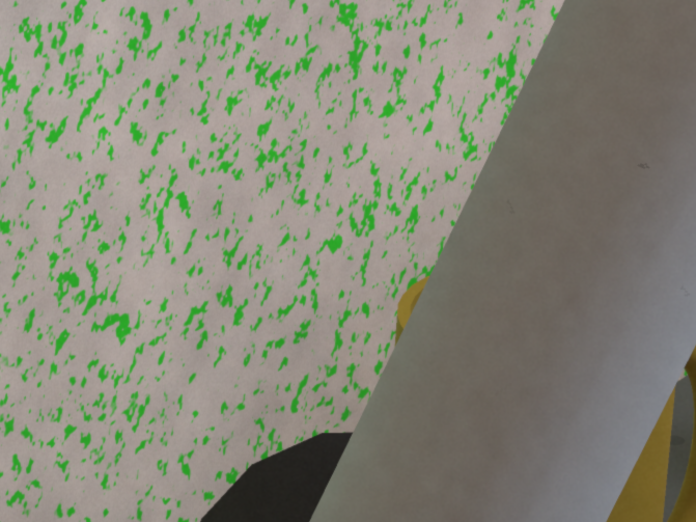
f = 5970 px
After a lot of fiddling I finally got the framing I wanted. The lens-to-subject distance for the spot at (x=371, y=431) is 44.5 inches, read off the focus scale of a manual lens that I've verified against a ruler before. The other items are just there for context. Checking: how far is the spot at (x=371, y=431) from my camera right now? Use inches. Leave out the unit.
44.5
